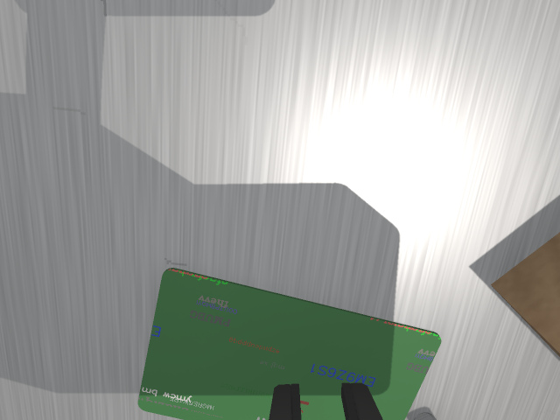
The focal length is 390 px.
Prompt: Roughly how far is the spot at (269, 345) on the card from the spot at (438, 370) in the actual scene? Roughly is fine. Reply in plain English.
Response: The distance is about 0.05 m.

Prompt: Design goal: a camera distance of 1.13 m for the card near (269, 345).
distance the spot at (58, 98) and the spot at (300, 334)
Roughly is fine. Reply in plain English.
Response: They're about 0.09 m apart.

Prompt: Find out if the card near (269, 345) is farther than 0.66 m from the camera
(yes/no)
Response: No

